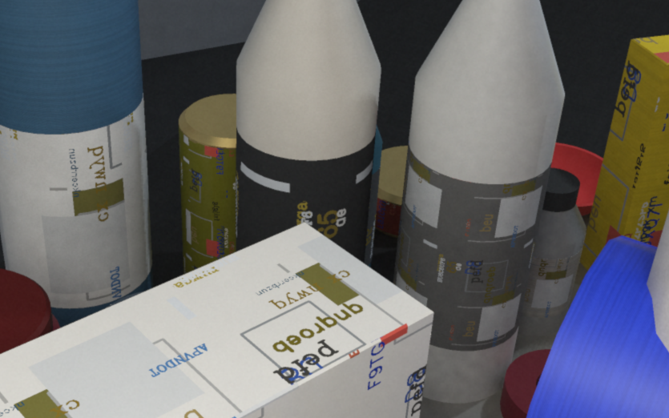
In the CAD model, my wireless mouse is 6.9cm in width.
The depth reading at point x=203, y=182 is 61.8cm.
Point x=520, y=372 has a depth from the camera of 59.7cm.
